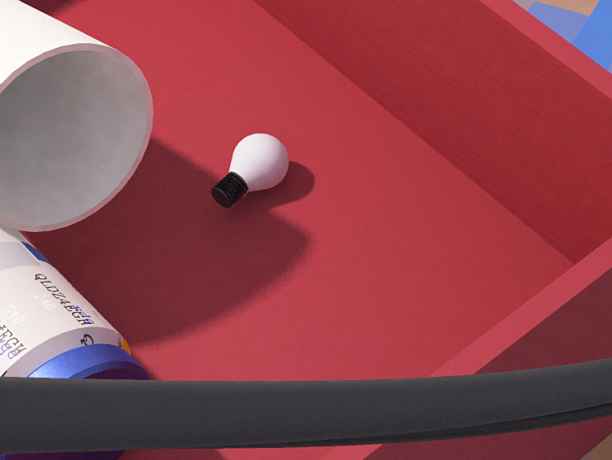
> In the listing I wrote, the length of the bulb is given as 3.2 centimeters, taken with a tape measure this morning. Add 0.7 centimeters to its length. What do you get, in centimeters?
3.9 centimeters.
